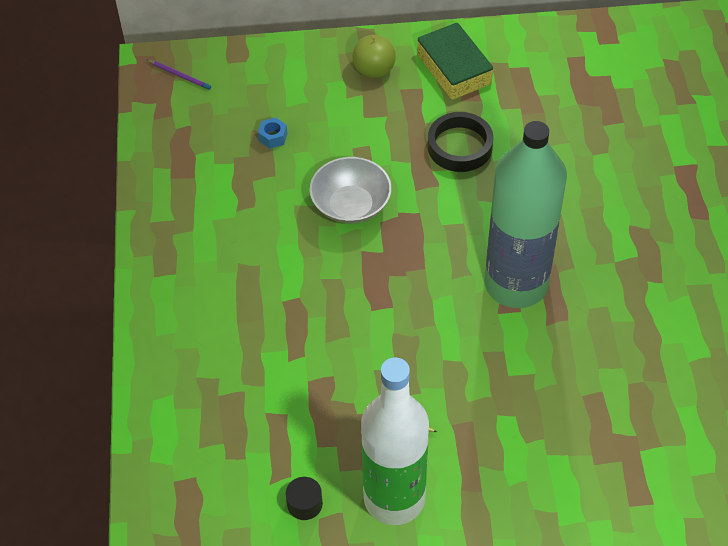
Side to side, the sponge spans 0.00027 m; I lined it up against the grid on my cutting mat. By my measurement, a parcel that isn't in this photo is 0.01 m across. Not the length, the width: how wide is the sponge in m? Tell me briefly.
0.00027 m can't be right. It looks like about 0.08 m.
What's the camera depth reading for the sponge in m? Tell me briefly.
Somewhere near 2.03 m.
